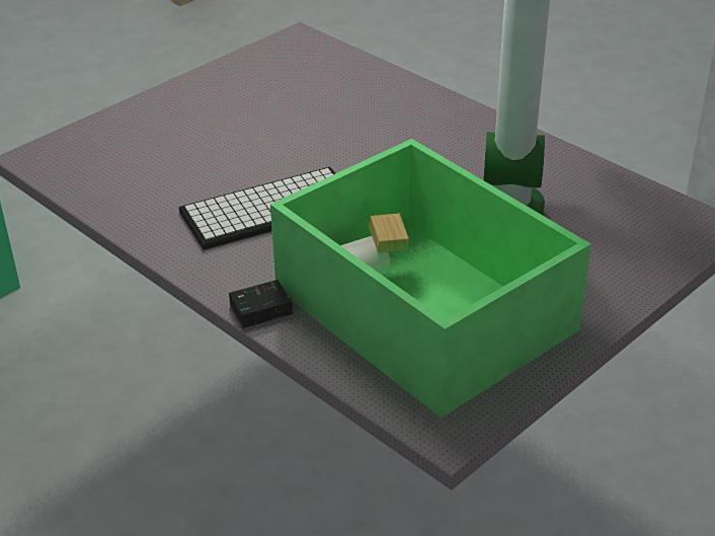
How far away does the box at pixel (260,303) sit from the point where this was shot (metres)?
It's about 1.91m away.
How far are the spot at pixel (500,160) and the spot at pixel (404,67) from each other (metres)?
It's about 2.12m.
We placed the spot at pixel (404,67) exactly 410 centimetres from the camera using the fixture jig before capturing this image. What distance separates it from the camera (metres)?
Depth: 4.1m.
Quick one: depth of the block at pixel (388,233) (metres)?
1.93m from the camera.
